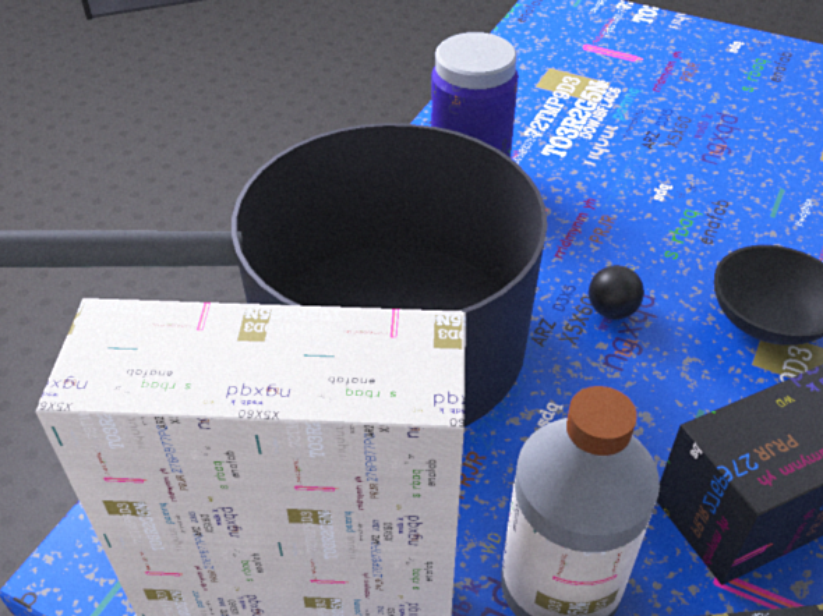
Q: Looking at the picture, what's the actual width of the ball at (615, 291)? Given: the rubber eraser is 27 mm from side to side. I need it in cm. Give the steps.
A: Depth ≈ 64.5 cm
Edges: (589, 291), (643, 291)
Size in the image = 643 − 589 = 54 px
Focal length ≈ 900 px
Actual size = depth × size in the image / focal length = 64.5 × 54 / 900 = 3.9 cm
